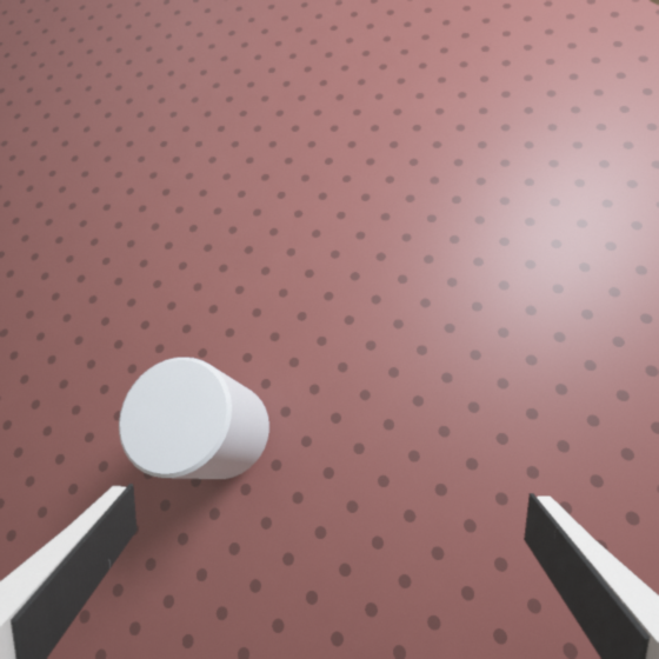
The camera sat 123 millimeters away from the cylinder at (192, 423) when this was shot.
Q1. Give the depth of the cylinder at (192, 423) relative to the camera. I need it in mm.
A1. I'll go with the given 123 millimeters.

